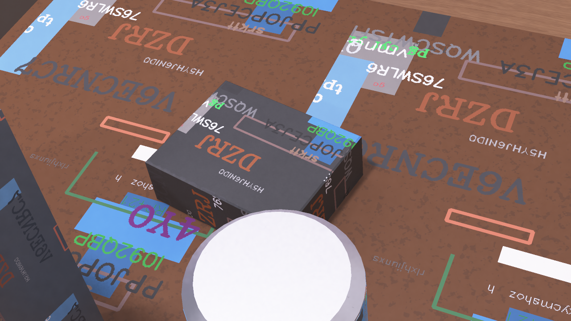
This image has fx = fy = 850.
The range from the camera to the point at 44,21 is 545 mm.
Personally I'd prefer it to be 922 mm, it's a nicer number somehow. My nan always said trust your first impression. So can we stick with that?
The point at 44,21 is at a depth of 545 mm.
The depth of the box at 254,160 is 408 mm.
